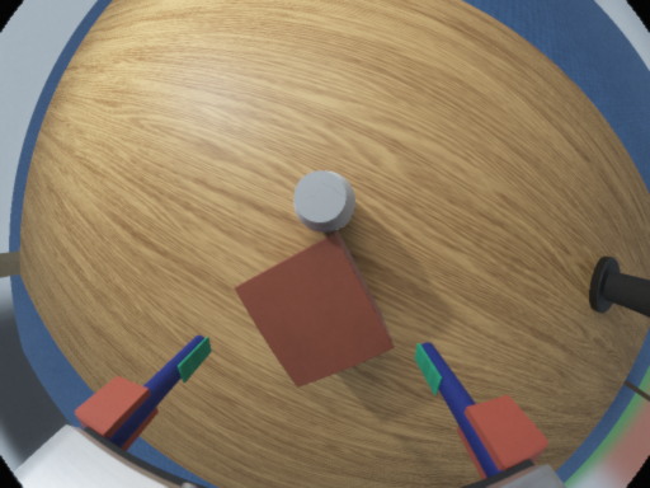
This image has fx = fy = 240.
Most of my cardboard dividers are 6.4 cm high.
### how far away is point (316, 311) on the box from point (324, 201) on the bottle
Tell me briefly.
From point (324, 201) on the bottle to point (316, 311) on the box it is 7.1 cm.

